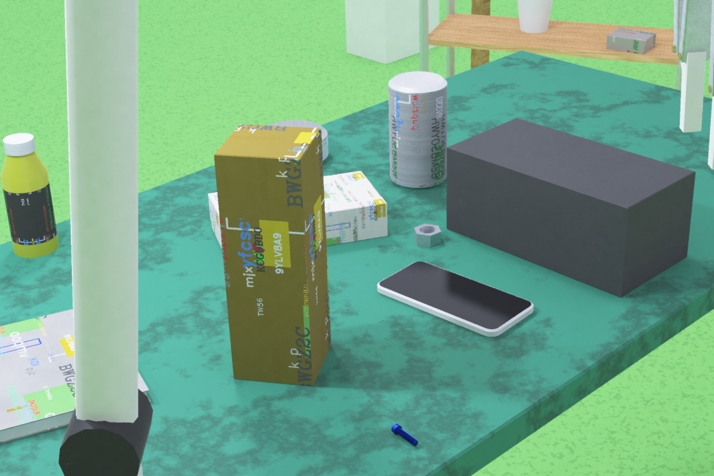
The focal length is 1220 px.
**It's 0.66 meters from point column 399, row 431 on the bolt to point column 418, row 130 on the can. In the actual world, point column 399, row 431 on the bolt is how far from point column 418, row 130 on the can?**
0.66 meters

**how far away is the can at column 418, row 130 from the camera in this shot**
1.864 meters

